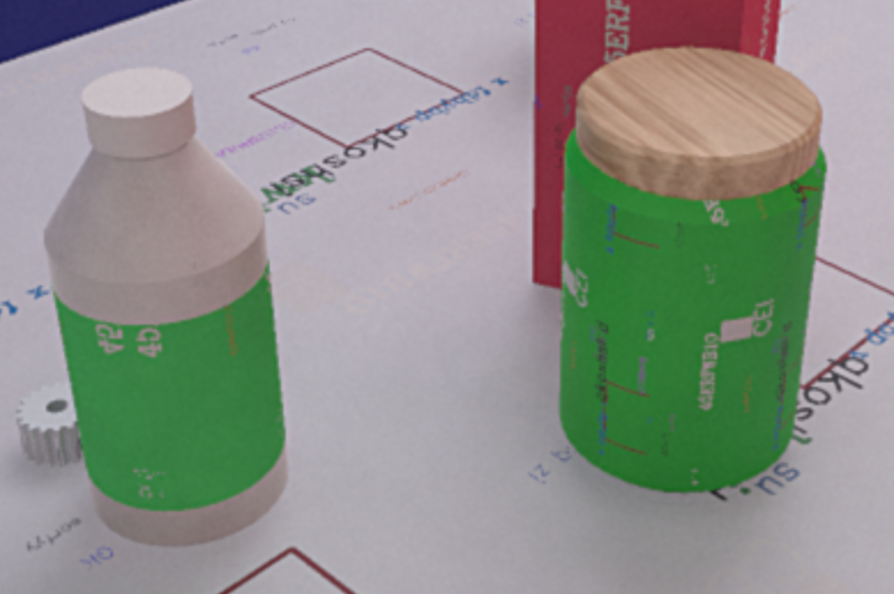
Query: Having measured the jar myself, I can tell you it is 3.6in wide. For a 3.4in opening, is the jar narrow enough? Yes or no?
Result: No
